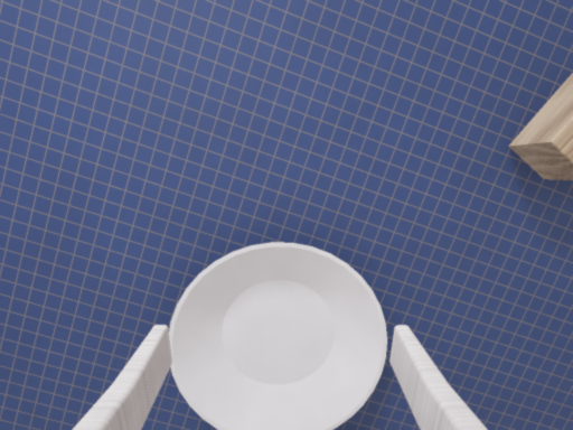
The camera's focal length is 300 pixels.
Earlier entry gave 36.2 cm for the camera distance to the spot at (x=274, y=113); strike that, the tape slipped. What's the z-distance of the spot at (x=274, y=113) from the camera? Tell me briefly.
The distance from the camera to the spot at (x=274, y=113) is 21.4 cm.
